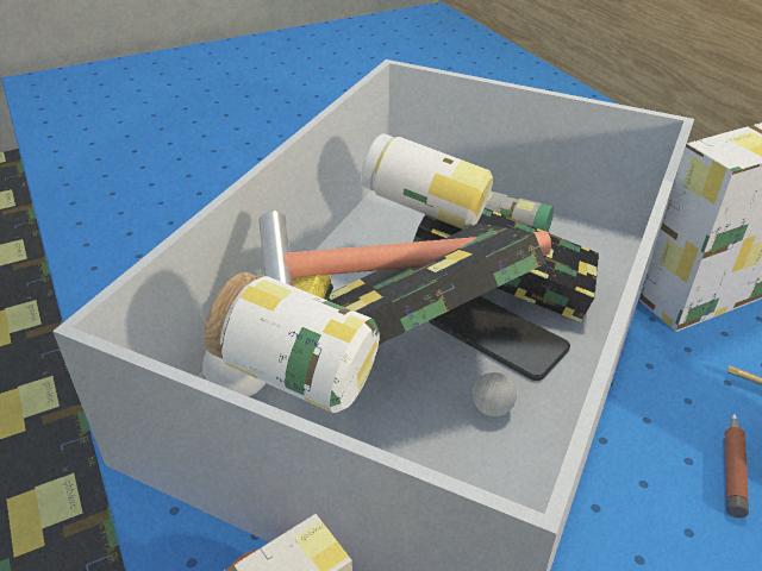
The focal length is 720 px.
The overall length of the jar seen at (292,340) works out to 13.3 cm.
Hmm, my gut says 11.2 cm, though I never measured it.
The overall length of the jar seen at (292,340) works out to 13.3 cm.
